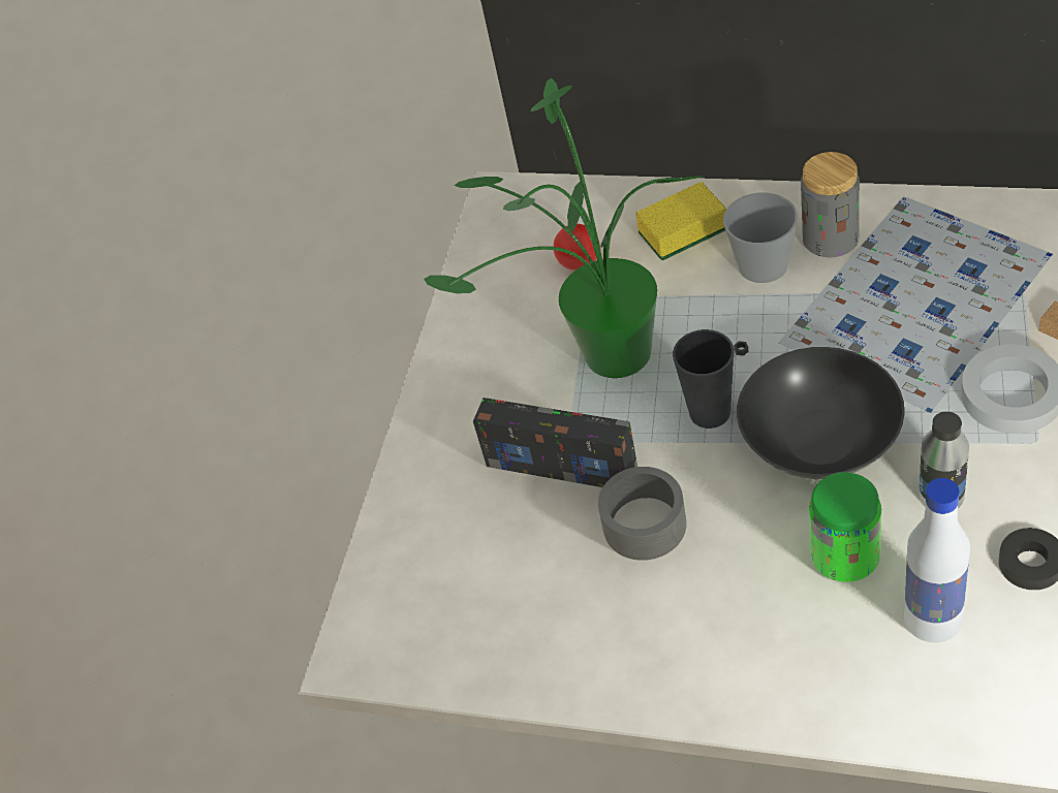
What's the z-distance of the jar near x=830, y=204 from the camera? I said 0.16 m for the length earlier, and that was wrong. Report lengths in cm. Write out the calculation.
Real span ~ 13.4 cm
Edges: (830, 152), (830, 256)
Span in the image = 256 - 152 = 104 px
Focal length ~ 1550 px
Depth = focal length * real span / span in the image = 1550 * 13.4 / 104 = 199.7 cm
